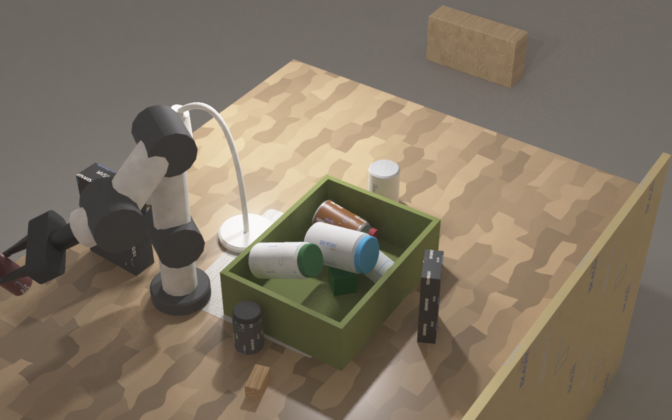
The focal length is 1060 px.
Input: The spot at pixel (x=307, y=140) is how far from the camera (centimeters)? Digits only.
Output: 276
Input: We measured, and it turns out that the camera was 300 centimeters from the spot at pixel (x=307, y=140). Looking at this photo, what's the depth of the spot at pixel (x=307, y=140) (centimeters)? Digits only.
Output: 300
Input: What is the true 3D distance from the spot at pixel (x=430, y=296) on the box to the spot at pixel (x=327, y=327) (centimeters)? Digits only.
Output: 23
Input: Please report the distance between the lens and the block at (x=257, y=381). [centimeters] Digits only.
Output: 225
